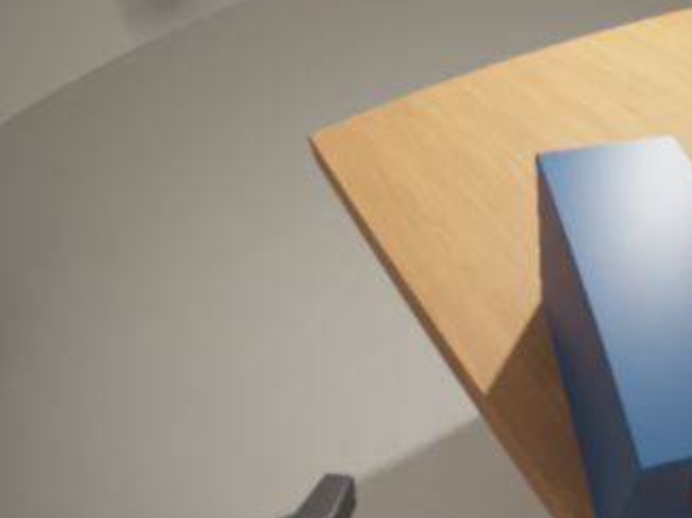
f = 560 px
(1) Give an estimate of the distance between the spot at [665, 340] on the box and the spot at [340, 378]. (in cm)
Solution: 118
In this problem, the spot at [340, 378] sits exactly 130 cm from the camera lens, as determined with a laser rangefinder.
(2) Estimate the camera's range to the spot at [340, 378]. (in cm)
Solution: 130
